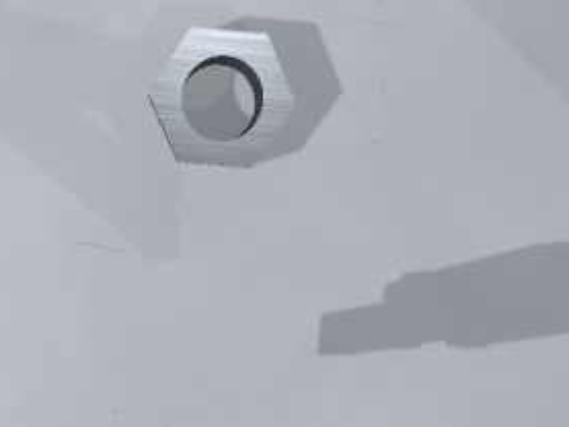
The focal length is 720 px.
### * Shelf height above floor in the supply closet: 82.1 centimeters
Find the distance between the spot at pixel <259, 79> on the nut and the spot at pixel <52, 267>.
Around 7.6 centimeters, point to point.

